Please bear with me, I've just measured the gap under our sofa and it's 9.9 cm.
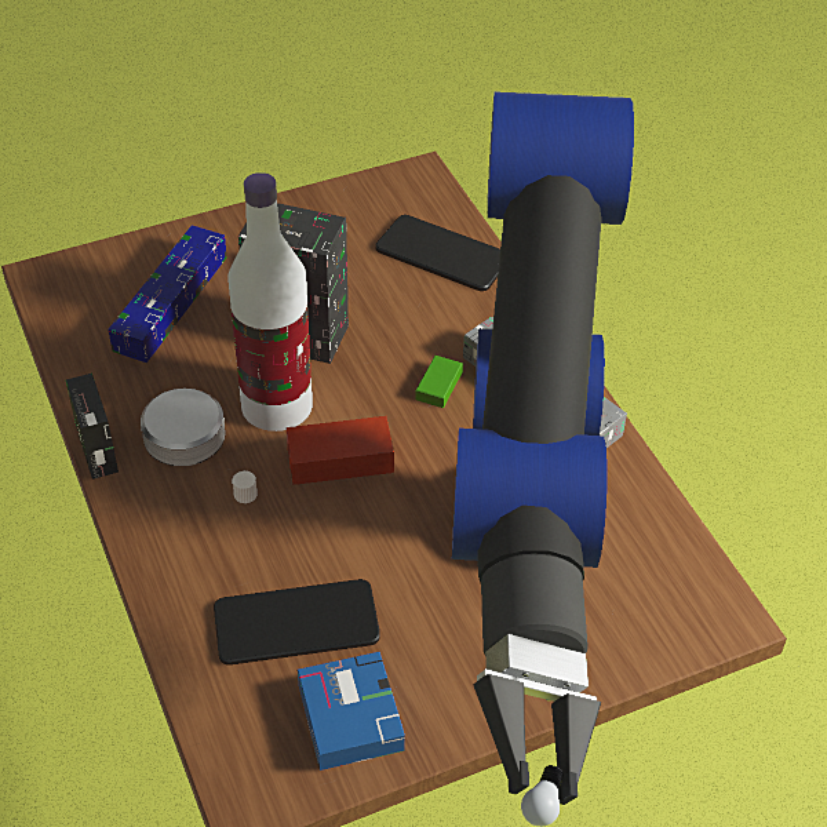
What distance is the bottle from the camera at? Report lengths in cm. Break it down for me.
True span ≈ 7.4 cm
Edge pixels: (231, 304), (306, 299)
Span in the image = sqrt((306 - 231)^2 + (304 - 299)^2) = 75 px
Focal length ≈ 1460 px
Depth = focal length * true span / span in the image = 1460 * 7.4 / 75 = 144.1 cm
